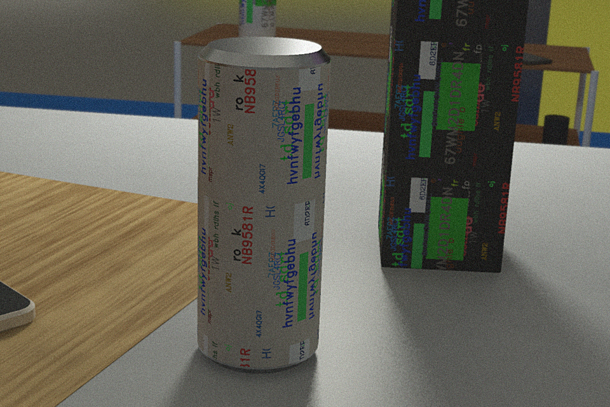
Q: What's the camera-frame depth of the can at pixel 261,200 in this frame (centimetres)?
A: approx. 39.4 cm
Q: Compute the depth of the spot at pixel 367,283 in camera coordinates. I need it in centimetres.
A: approx. 52.1 cm
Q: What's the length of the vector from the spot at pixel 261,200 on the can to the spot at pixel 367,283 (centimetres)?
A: approx. 14.2 cm
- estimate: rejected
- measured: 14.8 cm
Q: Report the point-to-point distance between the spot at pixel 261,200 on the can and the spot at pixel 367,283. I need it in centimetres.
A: 14.8 cm
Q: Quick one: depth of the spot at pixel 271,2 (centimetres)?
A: approx. 223.1 cm
